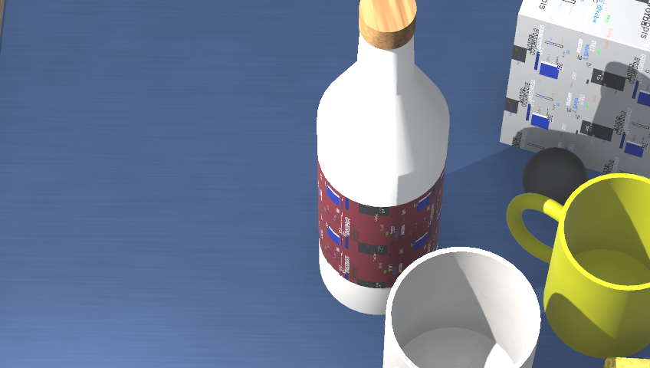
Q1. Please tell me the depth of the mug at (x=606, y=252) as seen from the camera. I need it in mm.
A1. Approximately 1308mm.

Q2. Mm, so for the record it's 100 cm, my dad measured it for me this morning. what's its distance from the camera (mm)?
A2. 1000mm.

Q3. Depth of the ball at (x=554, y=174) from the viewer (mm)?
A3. Approximately 988mm.

